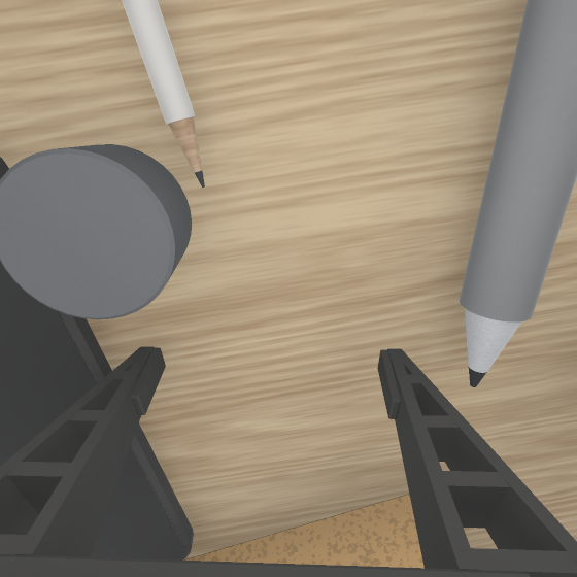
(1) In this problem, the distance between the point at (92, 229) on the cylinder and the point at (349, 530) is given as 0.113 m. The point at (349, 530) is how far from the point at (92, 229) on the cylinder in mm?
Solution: 113 millimeters
